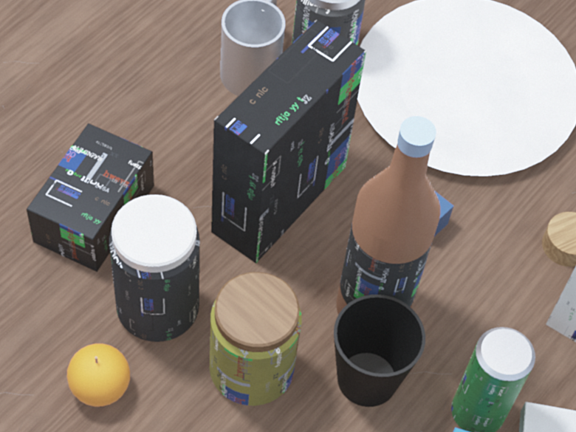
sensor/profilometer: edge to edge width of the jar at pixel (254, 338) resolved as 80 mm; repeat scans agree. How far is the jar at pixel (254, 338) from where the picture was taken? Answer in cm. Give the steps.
Actual span ≈ 8.0 cm (from the question)
Edge pixels: (210, 337), (298, 339)
Apparent span = √((298 − 210)² + (339 − 337)²) = 88 px
Focal length ≈ 1260 px
Depth = focal length × actual span ÷ apparent span = 1260 × 8.0 ÷ 88 = 114.5 cm
